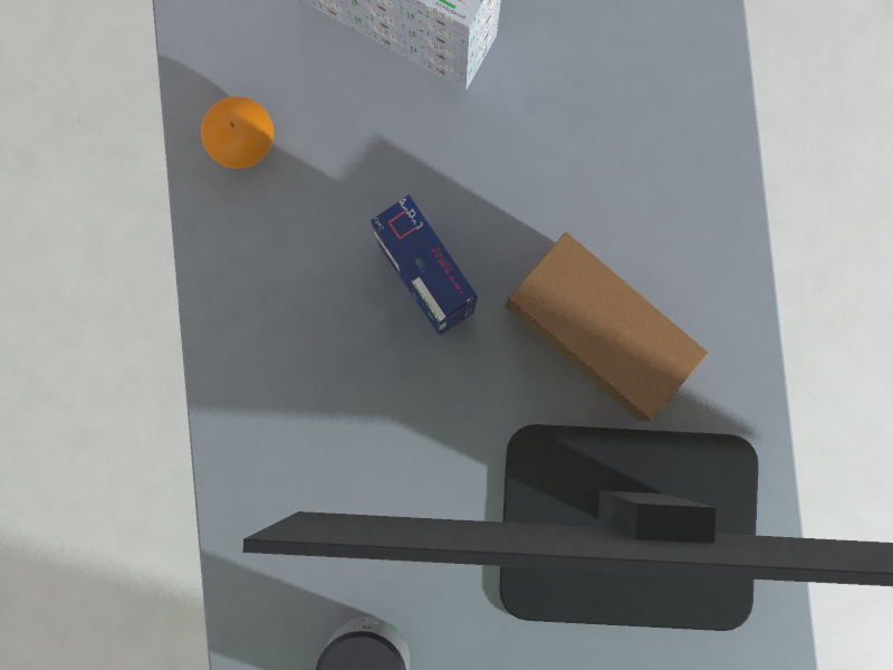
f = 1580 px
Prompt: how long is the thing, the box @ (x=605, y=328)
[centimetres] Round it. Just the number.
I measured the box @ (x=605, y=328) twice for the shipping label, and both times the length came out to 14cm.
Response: 14

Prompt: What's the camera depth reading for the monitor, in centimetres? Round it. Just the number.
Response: 99

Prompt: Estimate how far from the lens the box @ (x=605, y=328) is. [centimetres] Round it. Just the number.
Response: 118

